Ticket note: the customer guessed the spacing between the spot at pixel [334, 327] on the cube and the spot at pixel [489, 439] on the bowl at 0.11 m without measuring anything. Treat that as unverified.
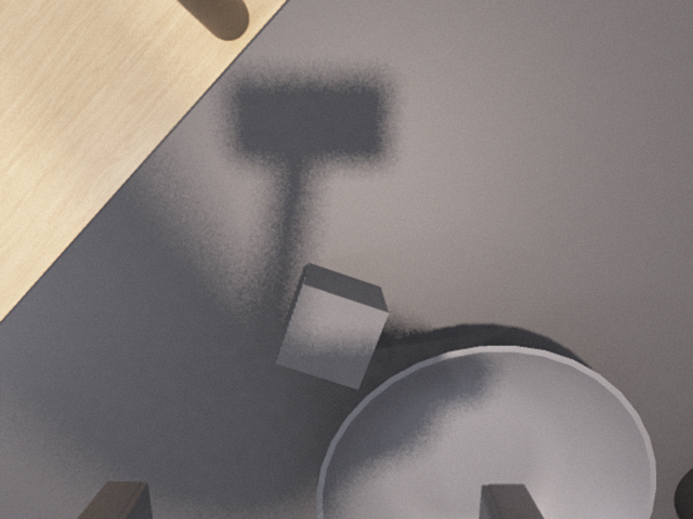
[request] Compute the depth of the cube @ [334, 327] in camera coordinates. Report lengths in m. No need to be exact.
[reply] 0.2 m
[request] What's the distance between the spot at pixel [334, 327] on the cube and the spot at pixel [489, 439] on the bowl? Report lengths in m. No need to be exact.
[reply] 0.13 m
